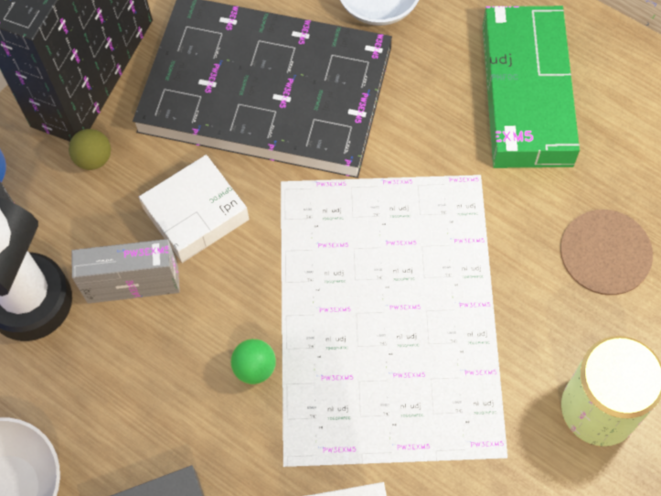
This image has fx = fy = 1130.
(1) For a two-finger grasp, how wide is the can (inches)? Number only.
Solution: 2.8
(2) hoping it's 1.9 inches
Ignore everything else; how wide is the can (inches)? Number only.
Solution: 2.8
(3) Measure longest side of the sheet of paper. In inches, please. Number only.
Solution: 11.6
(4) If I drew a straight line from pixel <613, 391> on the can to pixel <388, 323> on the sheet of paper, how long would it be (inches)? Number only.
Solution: 9.5
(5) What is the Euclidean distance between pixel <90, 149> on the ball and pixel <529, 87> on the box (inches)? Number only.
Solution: 18.1
